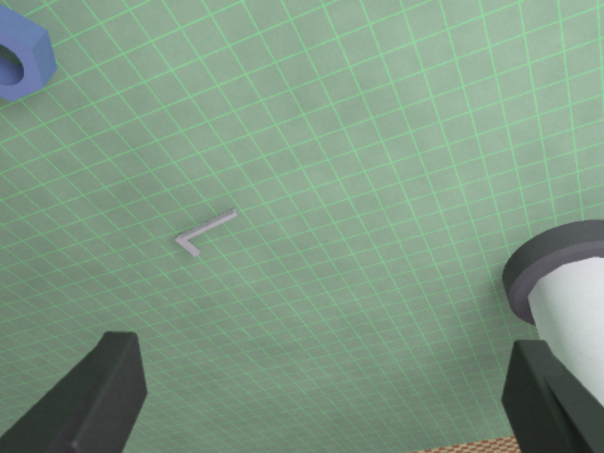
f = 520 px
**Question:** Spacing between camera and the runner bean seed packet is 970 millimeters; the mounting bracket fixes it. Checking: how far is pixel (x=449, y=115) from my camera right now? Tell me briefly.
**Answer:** Estimated at 251 millimeters.

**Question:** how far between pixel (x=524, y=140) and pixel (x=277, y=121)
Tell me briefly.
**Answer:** My estimate is 127 millimeters.

